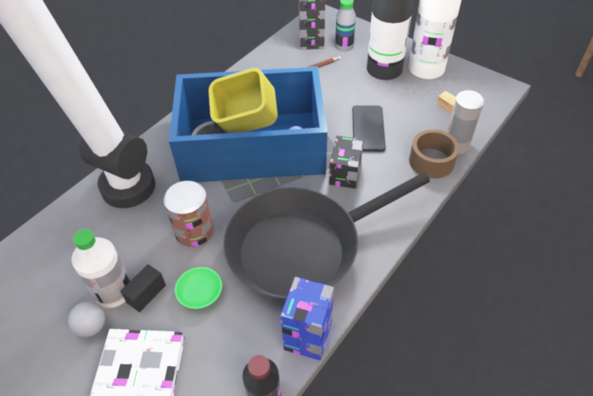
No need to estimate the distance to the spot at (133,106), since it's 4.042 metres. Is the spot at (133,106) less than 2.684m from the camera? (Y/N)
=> N.
